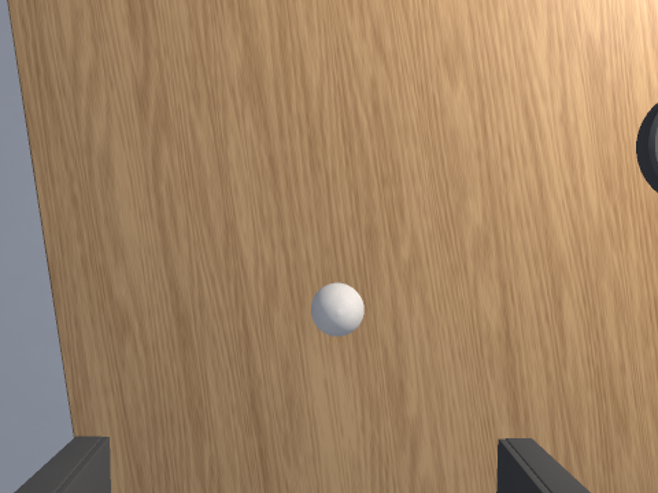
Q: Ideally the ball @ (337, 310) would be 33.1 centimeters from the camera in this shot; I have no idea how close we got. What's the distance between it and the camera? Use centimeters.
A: approx. 42.8 centimeters
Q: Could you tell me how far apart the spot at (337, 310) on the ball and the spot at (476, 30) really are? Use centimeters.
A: approx. 24 centimeters
